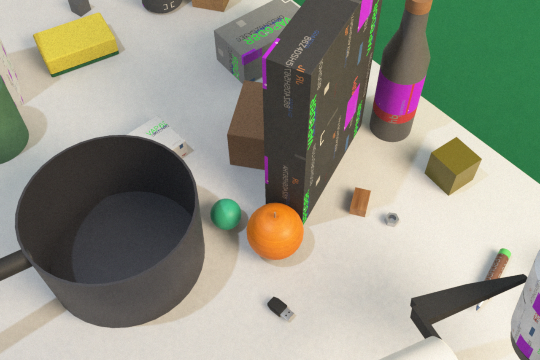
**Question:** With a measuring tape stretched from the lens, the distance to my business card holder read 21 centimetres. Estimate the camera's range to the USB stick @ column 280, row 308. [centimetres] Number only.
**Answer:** 72.1

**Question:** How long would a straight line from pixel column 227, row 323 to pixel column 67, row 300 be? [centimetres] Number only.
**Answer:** 18.2

